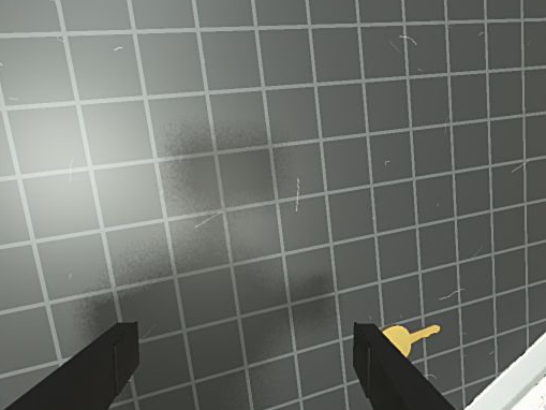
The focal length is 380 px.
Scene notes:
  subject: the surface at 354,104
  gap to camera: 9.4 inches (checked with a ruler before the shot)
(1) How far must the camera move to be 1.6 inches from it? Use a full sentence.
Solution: Going by the figure you gave, it's 7.8 inches.
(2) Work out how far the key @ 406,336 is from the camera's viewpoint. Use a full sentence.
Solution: The distance between the lens and the key @ 406,336 is 10.4 inches.
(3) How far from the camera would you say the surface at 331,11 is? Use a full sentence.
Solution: The camera is separated from the surface at 331,11 by 9 inches.
